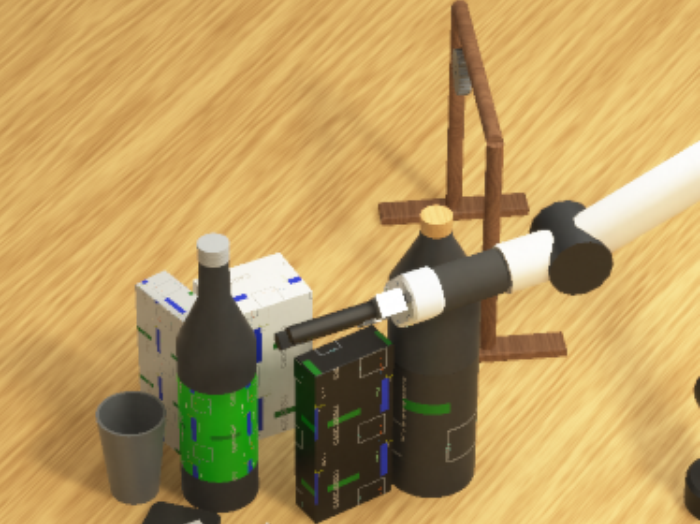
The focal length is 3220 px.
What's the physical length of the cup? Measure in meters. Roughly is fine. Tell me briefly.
I make the cup about 0.1 m.

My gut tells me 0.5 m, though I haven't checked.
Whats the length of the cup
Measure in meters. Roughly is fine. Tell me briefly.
Roughly 0.1 m.

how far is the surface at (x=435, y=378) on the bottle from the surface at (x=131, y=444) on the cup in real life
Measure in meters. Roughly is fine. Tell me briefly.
Straight line: 0.3 m.

